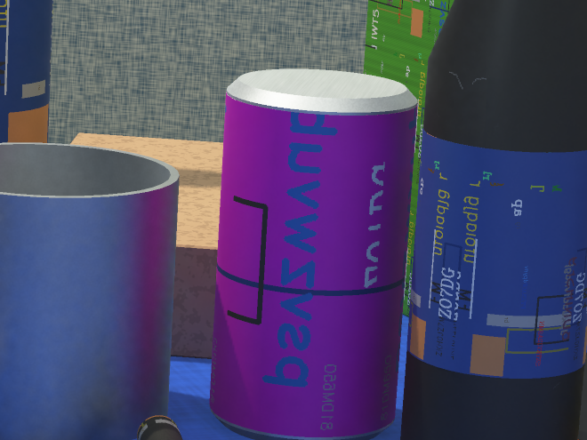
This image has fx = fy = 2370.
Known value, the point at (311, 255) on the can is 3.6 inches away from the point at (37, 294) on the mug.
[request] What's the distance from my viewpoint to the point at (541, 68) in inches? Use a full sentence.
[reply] The distance between the lens and the point at (541, 68) is 29.2 inches.
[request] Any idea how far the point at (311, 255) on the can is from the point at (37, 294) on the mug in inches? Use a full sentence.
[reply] The direct distance between the point at (311, 255) on the can and the point at (37, 294) on the mug works out to 3.6 inches.
